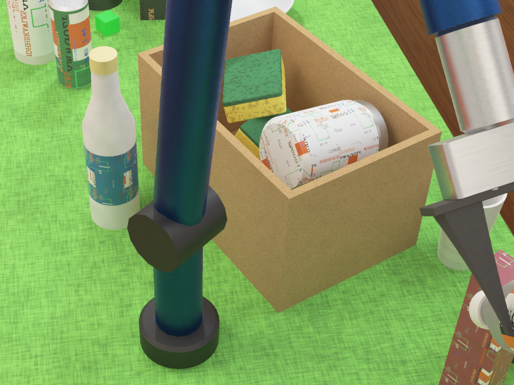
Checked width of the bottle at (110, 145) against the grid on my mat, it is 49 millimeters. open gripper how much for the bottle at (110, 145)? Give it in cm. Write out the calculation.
Physical size ≈ 4.9 cm (given)
No estimate is needed, so the answer is 4.9 cm.
